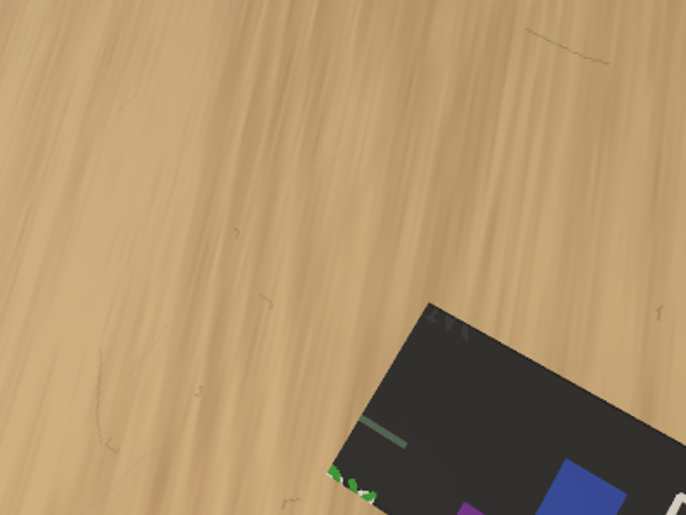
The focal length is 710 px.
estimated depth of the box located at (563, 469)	161 mm
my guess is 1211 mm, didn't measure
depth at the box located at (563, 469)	161 mm
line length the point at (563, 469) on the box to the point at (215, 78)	184 mm
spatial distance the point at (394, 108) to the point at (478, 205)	47 mm
